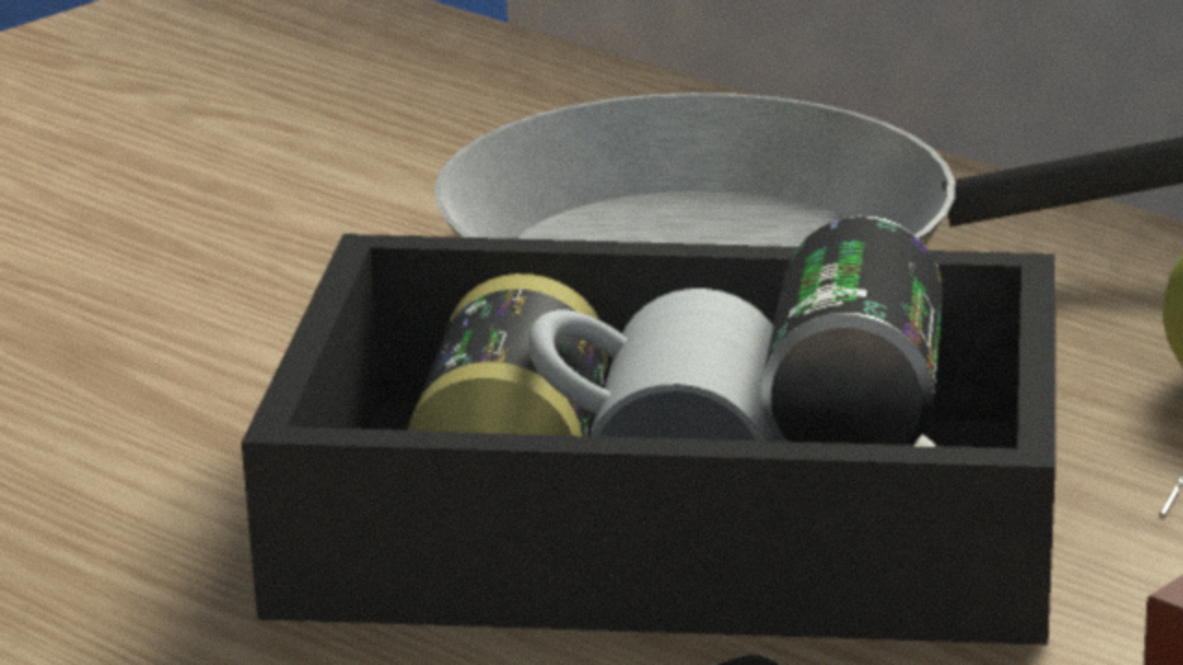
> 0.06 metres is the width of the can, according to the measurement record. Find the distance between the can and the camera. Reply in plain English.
1.17 metres from the camera.
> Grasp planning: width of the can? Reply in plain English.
0.06 metres wide.
